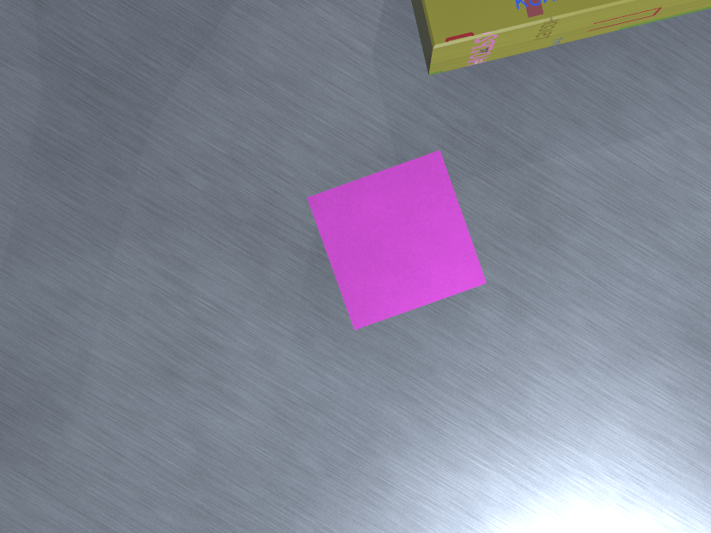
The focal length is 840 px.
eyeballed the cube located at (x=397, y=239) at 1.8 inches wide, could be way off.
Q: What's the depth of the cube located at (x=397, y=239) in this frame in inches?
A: about 9.8 inches
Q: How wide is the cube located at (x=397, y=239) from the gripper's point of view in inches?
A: about 1.6 inches
